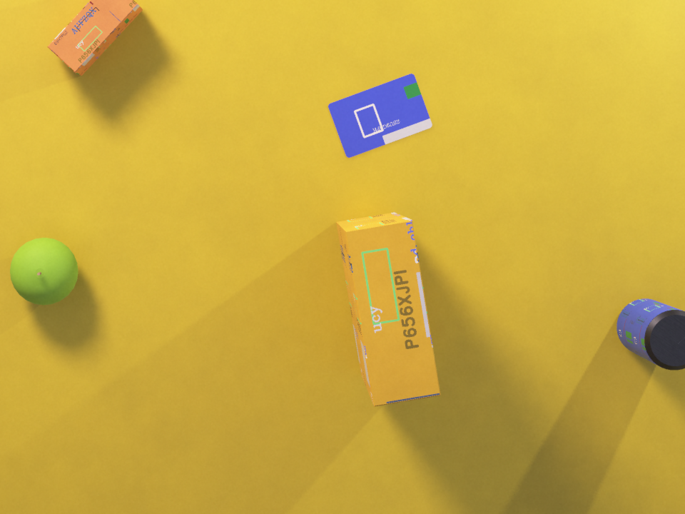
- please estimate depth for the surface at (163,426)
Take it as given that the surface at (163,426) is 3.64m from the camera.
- 3.64m.
